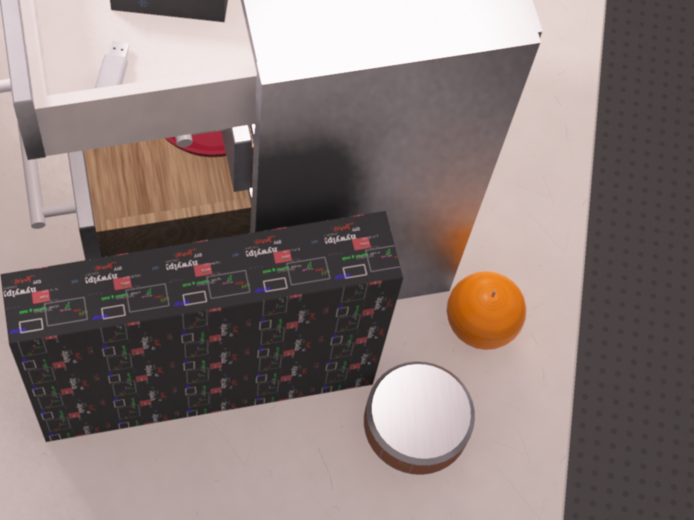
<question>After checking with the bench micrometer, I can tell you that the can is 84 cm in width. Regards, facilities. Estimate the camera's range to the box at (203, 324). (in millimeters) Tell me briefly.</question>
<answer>About 955 mm.</answer>
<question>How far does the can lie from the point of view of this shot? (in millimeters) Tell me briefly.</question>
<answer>1092 mm or so.</answer>
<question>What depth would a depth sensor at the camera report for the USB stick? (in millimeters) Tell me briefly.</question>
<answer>It's 921 mm away.</answer>
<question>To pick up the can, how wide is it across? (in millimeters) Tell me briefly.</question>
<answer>That 84 cm doesn't fit this picture. I'd estimate 84 mm.</answer>
